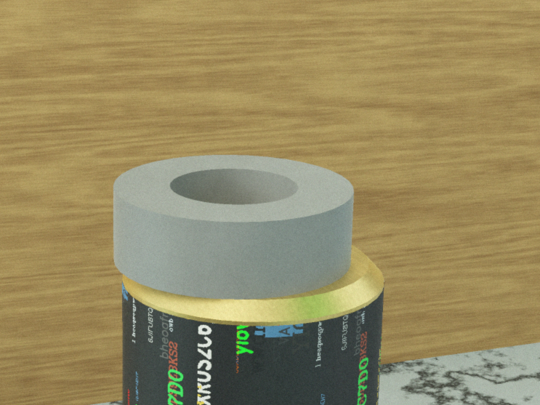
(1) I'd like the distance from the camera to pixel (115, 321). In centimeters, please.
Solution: 315.2
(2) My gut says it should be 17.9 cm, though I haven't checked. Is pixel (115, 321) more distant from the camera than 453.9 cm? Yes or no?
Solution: no
